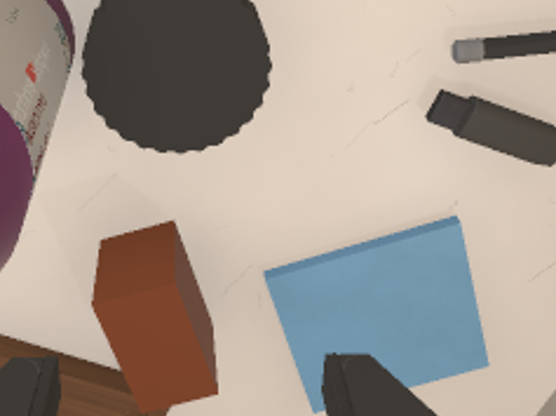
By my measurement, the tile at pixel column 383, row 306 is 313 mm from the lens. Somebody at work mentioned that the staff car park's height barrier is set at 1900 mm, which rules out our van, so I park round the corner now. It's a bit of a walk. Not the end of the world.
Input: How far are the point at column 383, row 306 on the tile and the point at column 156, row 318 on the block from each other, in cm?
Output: 10.2 centimetres
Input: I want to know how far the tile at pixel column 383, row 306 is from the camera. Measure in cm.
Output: 31.3 centimetres
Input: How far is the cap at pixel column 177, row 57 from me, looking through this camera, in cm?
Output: 22.1 centimetres
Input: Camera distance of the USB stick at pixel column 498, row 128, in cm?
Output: 26.8 centimetres
